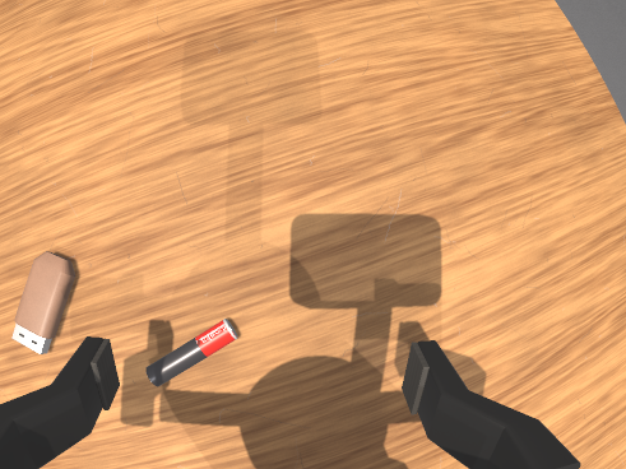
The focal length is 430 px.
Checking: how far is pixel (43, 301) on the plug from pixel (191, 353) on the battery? I'd say 3 inches.
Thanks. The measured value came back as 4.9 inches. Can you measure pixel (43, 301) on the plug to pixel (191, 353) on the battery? Straight line: 4.9 inches.
